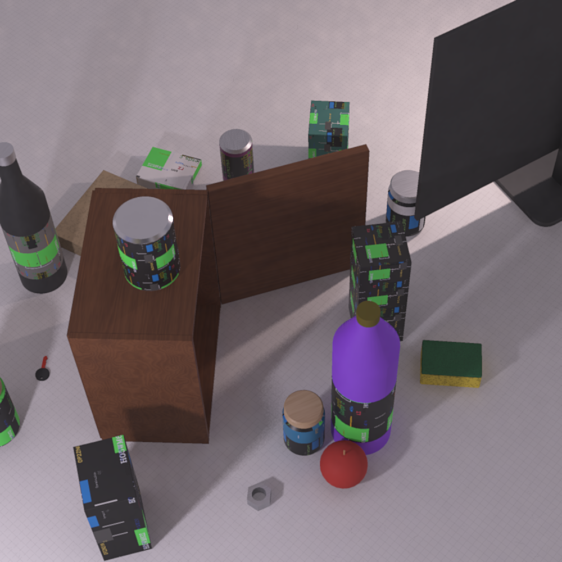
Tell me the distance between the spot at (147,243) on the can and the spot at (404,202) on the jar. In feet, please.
1.8

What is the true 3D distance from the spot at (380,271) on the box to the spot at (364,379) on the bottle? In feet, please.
0.6

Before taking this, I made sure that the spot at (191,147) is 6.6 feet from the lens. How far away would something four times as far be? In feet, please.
26.4

